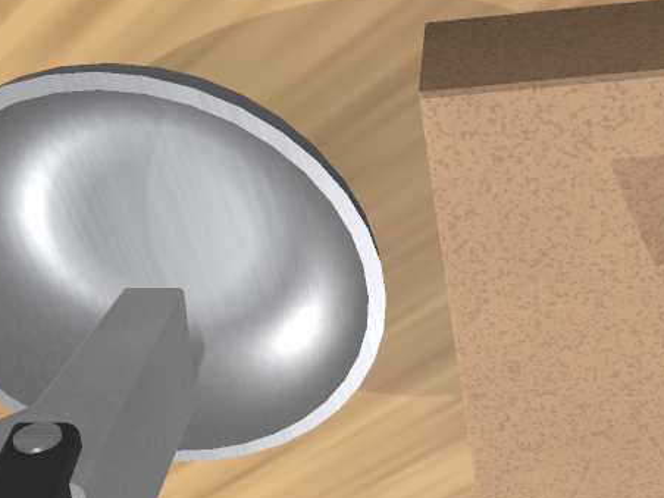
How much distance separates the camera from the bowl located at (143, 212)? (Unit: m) 0.2 m.
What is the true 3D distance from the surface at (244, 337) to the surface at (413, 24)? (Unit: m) 0.07 m.
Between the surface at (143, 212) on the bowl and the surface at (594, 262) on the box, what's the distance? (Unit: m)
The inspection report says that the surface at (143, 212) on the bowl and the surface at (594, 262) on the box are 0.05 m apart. 0.05 m.
